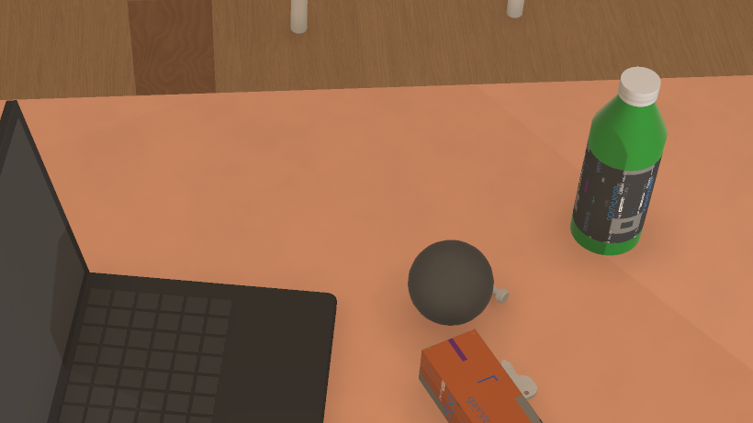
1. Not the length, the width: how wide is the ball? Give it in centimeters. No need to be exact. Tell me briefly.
Probably around 7 centimeters.
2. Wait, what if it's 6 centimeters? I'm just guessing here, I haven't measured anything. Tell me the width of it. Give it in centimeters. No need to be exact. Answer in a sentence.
I'd put it at 7 centimeters.
